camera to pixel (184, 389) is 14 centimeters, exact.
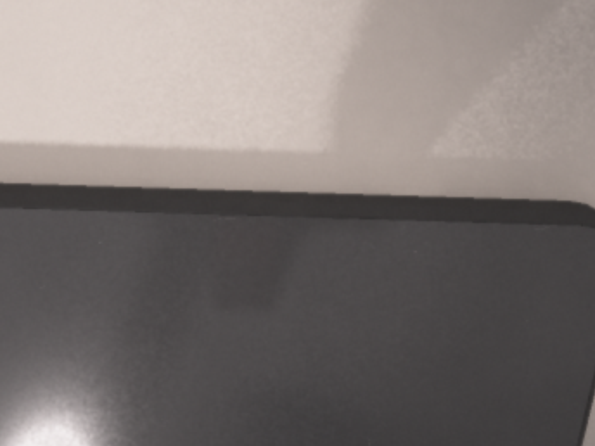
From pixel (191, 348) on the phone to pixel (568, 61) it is 8 centimeters.
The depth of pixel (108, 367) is 14 centimeters.
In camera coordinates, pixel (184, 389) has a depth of 14 centimeters.
